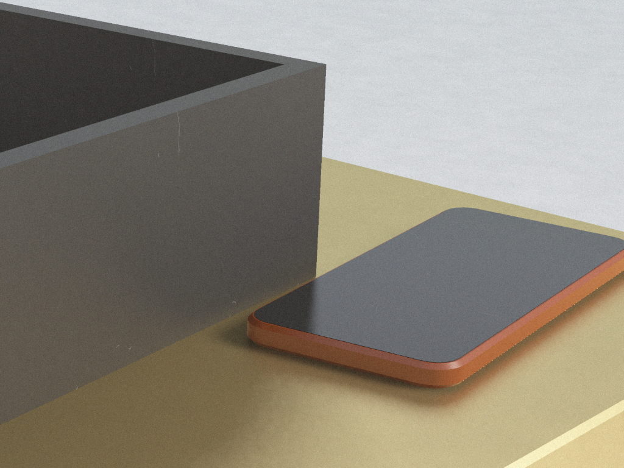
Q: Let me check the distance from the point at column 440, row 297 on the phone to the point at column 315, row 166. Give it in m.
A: 0.064m
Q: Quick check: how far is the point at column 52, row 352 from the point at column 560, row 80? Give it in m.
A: 3.762m
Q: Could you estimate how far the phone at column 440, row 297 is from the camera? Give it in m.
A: 0.687m
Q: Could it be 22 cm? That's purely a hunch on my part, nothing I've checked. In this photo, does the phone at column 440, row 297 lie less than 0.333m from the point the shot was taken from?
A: Nope
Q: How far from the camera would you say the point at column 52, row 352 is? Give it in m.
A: 0.606m
